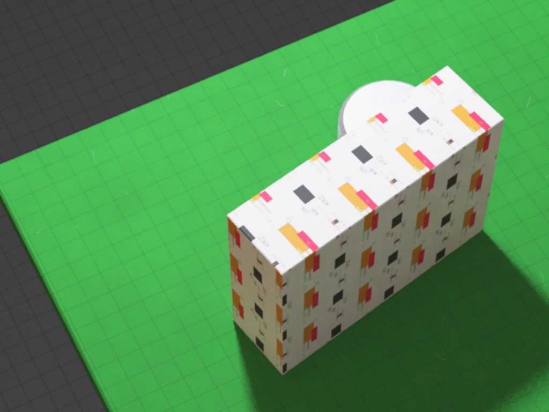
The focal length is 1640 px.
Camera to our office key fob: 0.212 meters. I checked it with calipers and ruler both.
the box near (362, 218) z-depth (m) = 1.165
